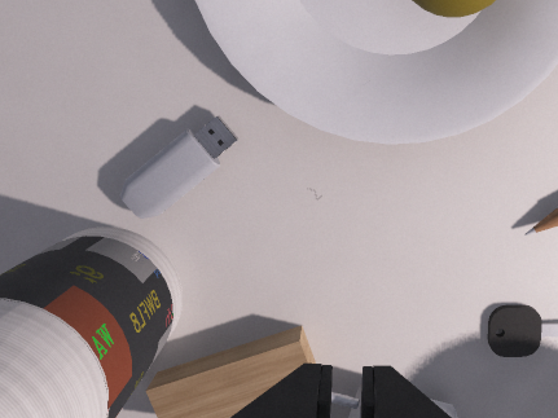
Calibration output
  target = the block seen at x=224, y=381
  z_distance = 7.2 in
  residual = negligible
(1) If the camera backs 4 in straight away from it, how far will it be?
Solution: 11.2 in
